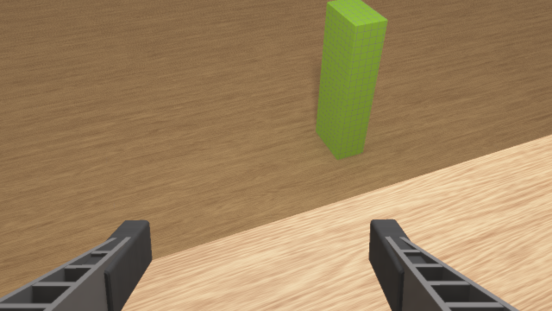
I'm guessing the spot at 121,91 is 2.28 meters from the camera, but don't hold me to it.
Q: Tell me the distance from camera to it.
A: 2.02 meters.
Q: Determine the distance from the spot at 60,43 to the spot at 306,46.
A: 1.34 meters.
